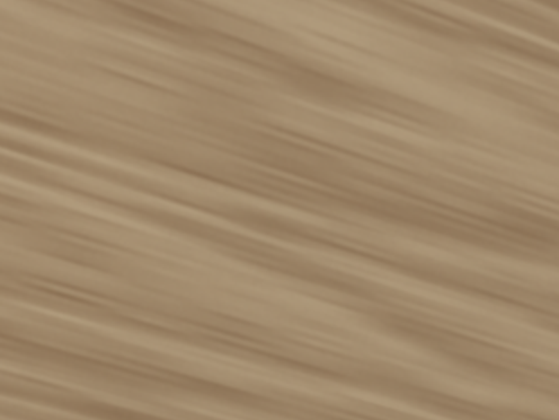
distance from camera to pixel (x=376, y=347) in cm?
about 25.7 centimetres
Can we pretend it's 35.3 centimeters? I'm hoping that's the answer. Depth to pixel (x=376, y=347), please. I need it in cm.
about 25.7 centimetres
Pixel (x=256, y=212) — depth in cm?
about 24.6 centimetres
